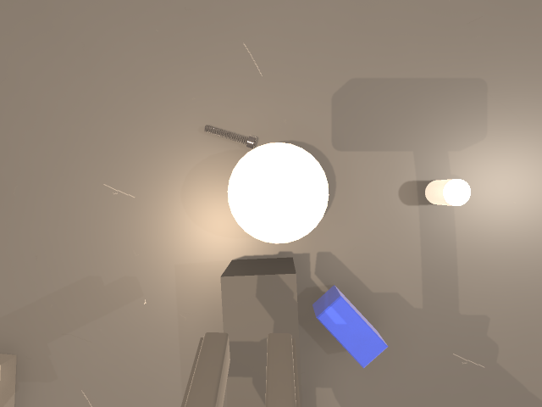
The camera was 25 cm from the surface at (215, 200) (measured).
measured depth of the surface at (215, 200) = 25 cm
